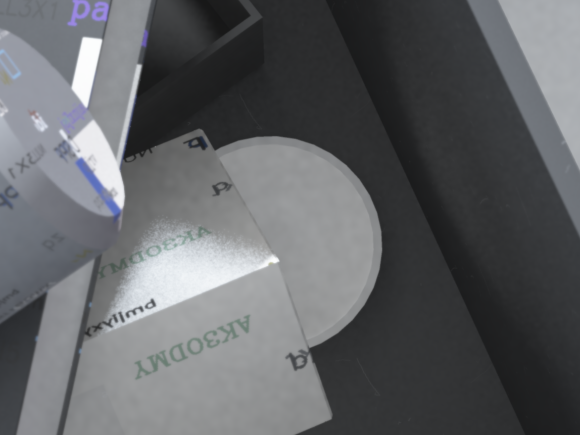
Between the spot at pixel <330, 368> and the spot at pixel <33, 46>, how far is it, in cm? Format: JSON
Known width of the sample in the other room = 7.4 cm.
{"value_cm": 21}
